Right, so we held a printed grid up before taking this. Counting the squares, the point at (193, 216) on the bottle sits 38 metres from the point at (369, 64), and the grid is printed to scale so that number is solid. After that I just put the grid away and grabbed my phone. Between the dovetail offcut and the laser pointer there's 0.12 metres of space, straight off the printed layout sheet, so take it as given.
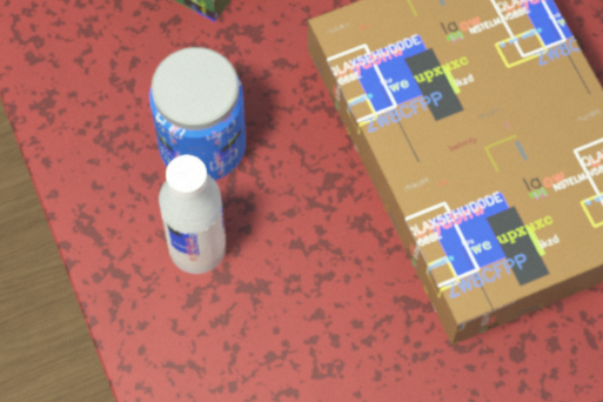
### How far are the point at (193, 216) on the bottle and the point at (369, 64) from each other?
That 38 metres doesn't fit this picture. I'd estimate 0.23 metres.

